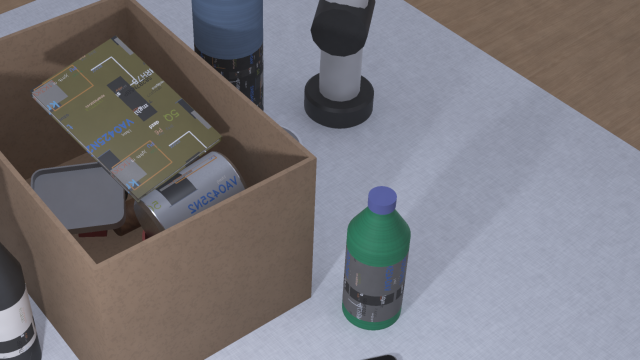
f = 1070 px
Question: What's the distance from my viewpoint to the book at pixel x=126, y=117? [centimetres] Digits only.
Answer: 119.4

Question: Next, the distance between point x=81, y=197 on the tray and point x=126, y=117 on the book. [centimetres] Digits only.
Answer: 15.8

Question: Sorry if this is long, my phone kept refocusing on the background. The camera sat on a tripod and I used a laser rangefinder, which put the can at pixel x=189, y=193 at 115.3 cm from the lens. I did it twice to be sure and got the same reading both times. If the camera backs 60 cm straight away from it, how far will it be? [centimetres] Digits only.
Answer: 175.3

